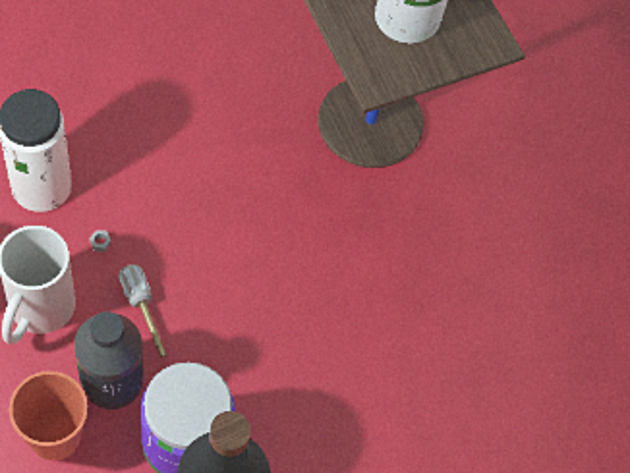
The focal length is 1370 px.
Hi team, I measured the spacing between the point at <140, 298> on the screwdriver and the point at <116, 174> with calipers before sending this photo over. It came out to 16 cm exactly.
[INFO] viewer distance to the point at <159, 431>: 121.5 cm
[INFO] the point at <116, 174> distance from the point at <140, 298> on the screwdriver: 16 cm
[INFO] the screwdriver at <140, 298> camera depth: 137.5 cm
